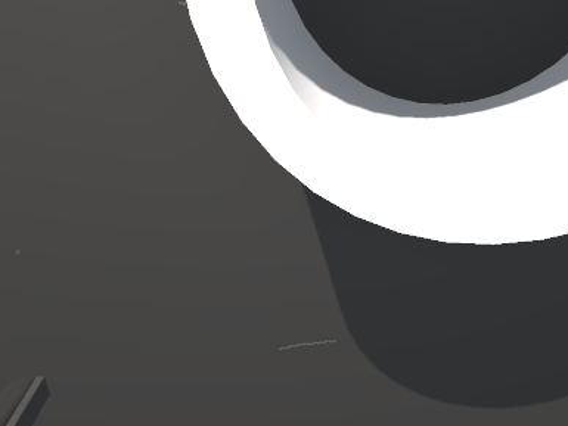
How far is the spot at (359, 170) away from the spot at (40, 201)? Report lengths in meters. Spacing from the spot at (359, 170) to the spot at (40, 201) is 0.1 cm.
It looks closer to 0.1 meters, so I'd double-check that 0.1 cm.
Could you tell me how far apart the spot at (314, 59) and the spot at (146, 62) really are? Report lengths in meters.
0.043 meters
